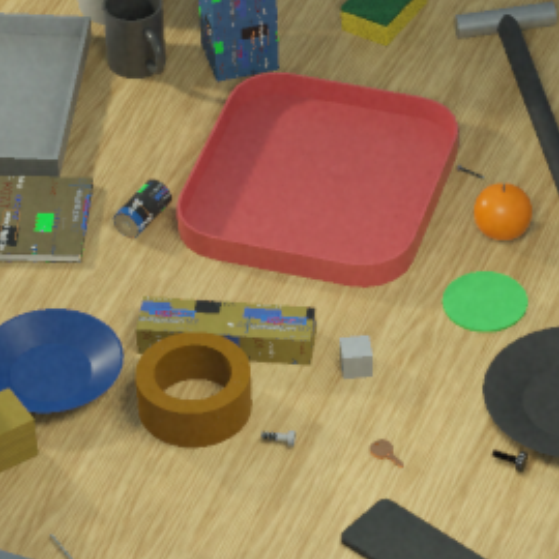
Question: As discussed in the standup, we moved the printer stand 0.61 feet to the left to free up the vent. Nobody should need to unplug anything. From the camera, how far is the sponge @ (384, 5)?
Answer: 11.4 feet.

